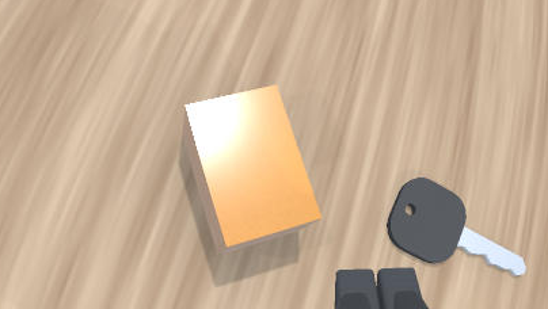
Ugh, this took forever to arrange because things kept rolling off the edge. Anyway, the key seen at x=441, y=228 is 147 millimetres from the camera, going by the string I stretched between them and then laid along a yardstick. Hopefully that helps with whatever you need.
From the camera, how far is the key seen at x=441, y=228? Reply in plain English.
147 millimetres.

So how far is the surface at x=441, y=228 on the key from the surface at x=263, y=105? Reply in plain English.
65 millimetres

